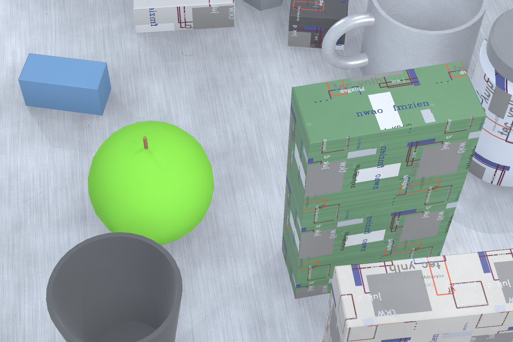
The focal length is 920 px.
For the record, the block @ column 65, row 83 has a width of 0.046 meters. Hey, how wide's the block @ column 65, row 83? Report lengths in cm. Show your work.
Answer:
True span ≈ 4.6 cm (from the question)
No estimate is needed, so the answer is 4.6 cm.
